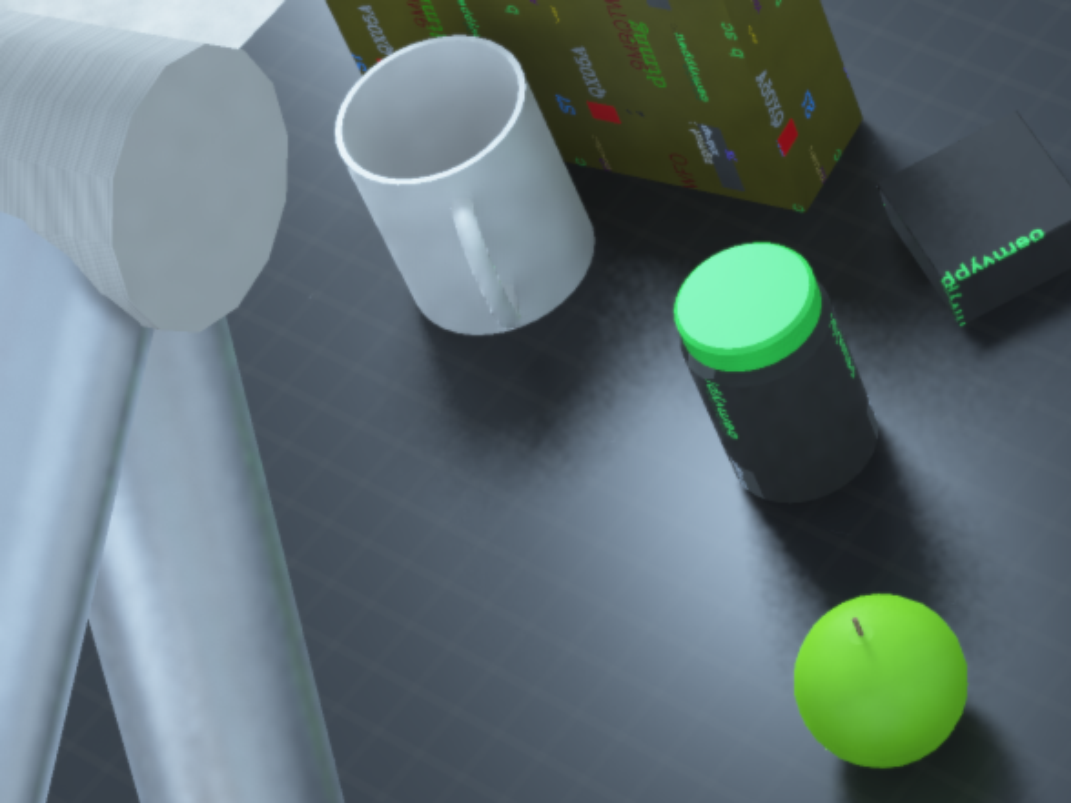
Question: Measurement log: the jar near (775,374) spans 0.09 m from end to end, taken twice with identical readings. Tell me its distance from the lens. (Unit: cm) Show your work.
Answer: Real size = 9.0 cm, as given
Edges: (725, 250), (823, 493)
Size in the image = sqrt((823 - 725)^2 + (493 - 250)^2) = 262 px
Focal length: about 4170 px
Distance from the camera = focal length * real size / size in the image = 4170 * 9.0 / 262 = 143.2 cm
